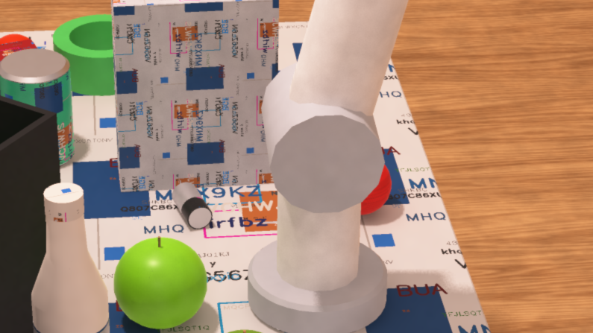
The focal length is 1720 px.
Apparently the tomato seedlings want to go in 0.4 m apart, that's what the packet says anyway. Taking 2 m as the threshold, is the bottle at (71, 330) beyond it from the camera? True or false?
False

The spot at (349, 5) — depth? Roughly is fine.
Close to 1.4 m.

